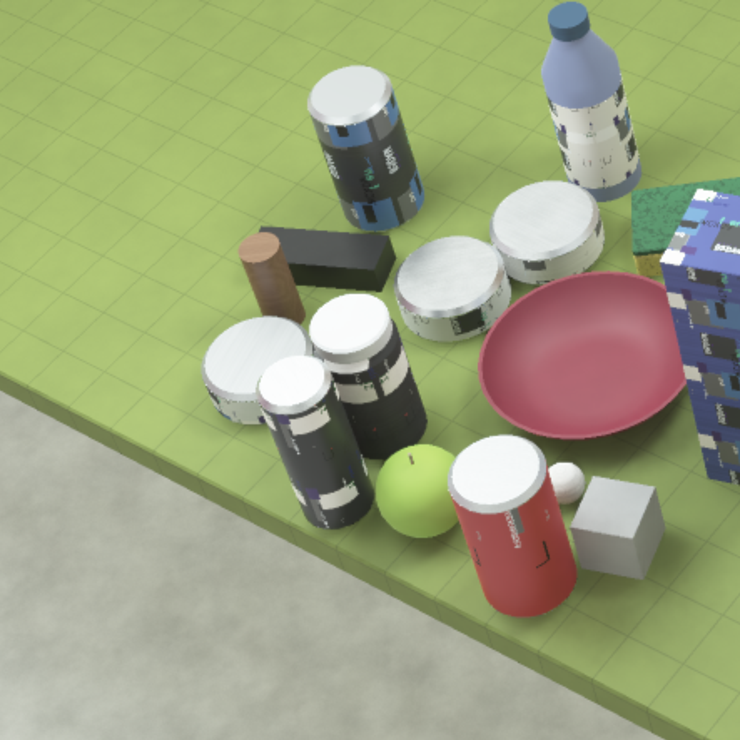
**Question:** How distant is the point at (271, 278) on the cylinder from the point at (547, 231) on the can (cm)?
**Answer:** Around 21 centimeters, point to point.

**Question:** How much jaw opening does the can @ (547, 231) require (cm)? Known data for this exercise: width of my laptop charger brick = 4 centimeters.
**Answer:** 8 centimeters, roughly.

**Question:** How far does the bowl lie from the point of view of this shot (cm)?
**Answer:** Its depth is about 192 centimeters.

